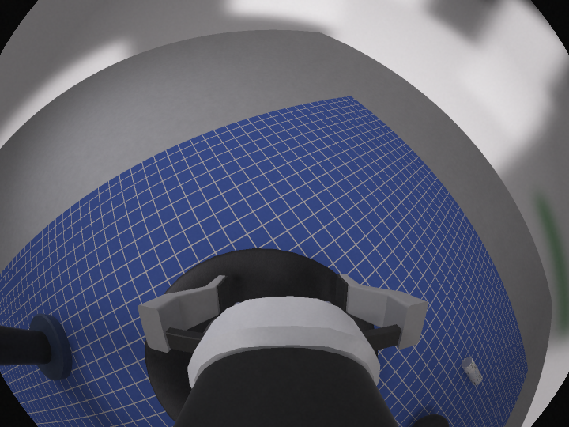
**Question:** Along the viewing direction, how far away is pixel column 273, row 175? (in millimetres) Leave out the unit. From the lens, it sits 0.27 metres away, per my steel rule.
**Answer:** 270

